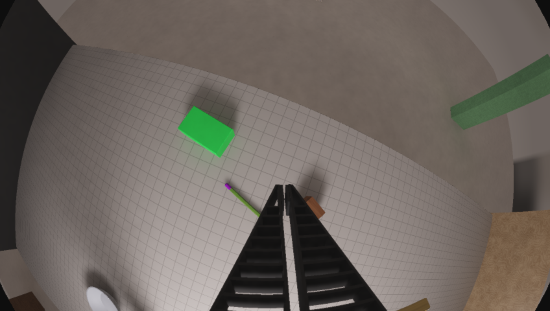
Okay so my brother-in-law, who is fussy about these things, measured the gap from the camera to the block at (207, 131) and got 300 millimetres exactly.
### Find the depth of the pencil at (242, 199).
The camera is 316 millimetres from the pencil at (242, 199).

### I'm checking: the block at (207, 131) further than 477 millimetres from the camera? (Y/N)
N.

